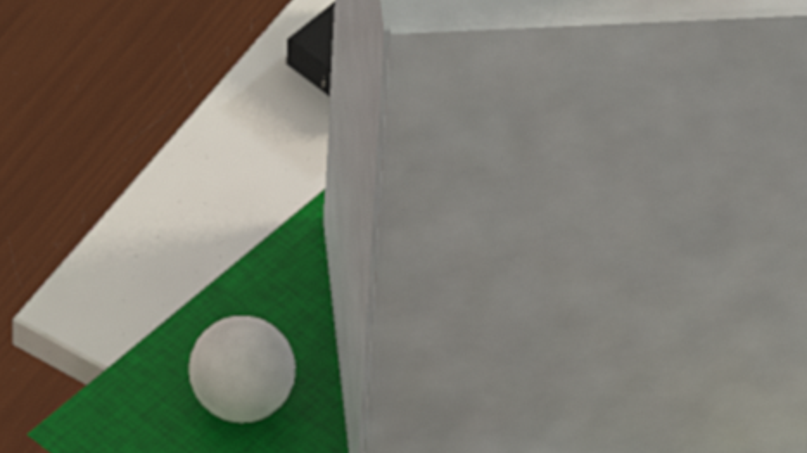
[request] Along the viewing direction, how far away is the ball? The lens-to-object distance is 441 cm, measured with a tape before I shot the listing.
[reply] 441 cm.
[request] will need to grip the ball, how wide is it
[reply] 6 cm.
